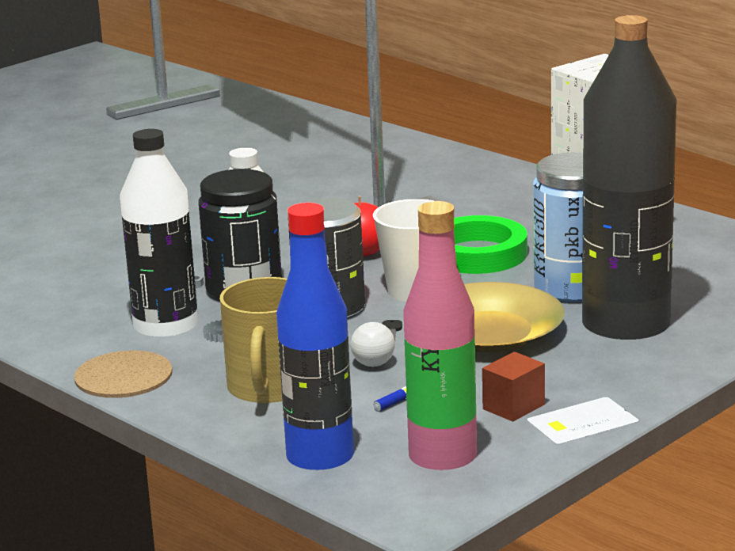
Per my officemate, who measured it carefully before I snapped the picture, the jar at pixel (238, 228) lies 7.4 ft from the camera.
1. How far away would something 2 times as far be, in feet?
14.8 ft
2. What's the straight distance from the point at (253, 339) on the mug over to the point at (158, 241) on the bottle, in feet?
0.8 ft
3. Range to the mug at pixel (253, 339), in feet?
6.5 ft
